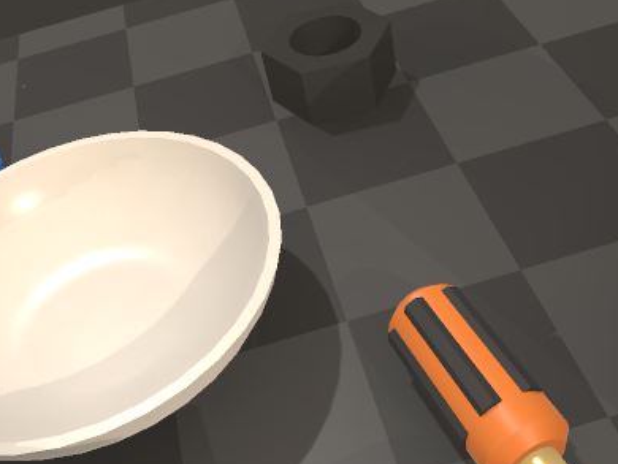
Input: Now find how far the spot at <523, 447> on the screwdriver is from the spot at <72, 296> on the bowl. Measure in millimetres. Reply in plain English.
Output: About 132 millimetres, straight-line.
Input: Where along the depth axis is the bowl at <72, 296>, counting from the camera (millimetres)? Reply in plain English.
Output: Somewhere near 228 millimetres.
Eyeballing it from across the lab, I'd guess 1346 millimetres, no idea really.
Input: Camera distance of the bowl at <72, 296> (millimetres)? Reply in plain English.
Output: I'd estimate 228 millimetres.
